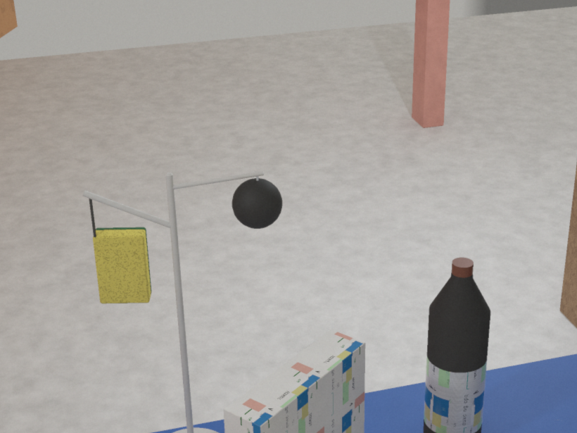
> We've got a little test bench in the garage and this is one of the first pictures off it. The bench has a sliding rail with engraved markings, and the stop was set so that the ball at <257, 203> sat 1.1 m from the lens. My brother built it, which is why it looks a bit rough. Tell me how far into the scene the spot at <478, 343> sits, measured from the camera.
That's 1.21 m.
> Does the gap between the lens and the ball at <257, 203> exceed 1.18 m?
no
